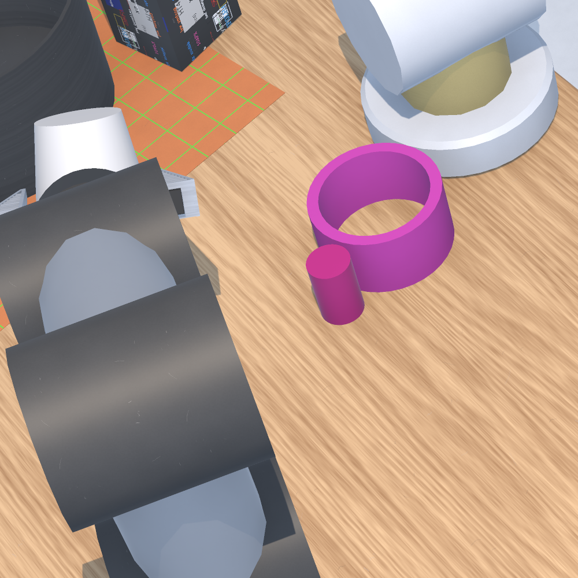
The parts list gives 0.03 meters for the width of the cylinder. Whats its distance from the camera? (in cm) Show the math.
Actual size ≈ 3.0 cm (given)
Edges: (313, 291), (356, 277)
Apparent size = √((356 − 313)² + (291 − 277)²) = 45 px
Focal length ≈ 2500 px
Distance from the camera = focal length × actual size / apparent size = 2500 × 3.0 / 45 = 166.7 cm
